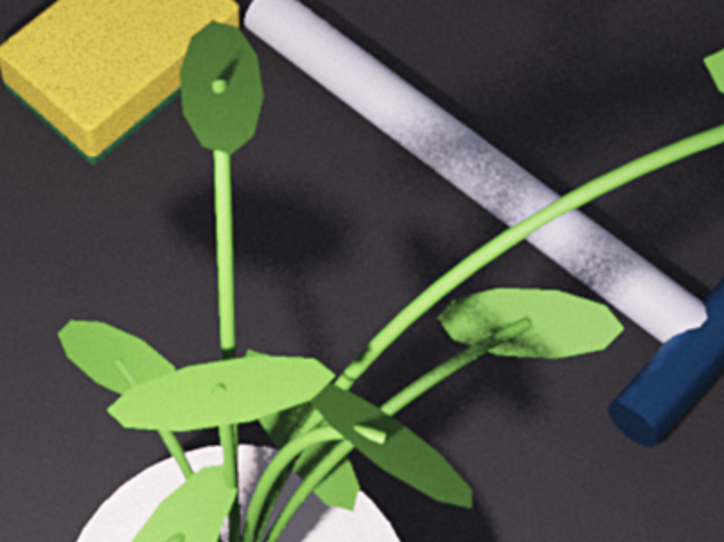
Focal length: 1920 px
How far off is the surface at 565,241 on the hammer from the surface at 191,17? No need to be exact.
21 centimeters.
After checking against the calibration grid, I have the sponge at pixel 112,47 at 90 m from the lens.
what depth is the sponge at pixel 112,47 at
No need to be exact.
It looks closer to 90 centimeters, so I'd double-check that 90 m.
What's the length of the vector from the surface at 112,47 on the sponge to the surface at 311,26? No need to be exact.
10 centimeters.
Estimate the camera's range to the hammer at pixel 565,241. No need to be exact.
88 centimeters.
